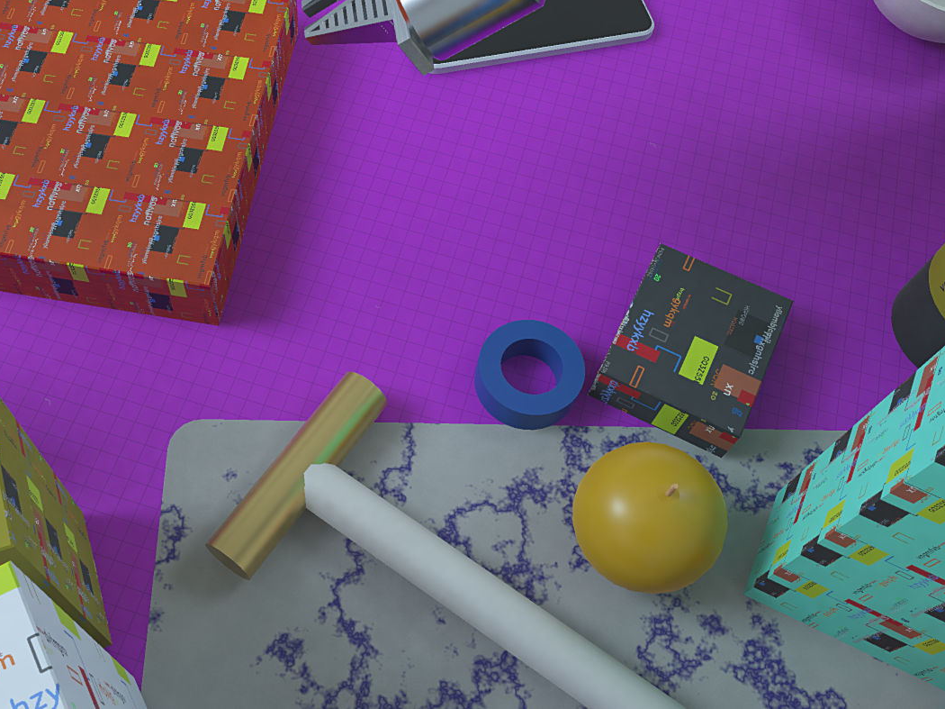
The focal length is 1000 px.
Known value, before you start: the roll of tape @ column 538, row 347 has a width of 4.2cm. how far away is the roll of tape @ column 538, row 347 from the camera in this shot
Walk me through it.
Actual size = 4.2 cm, as given
Opposite edges: (479, 358), (579, 391)
Size in the image = √((579 − 479)² + (391 − 358)²) = 105 px
Distance = focal length × actual size ÷ size in the image = 1000 × 4.2 ÷ 105 = 40.0 cm
